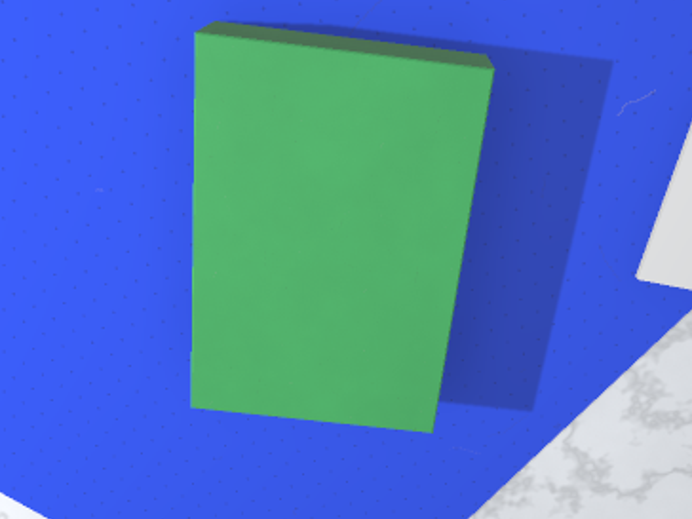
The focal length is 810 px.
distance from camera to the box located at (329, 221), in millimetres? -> 387 mm
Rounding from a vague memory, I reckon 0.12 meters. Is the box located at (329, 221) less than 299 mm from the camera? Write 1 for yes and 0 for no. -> 0
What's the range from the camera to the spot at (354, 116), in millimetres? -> 367 mm
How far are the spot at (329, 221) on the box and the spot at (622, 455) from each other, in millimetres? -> 241 mm
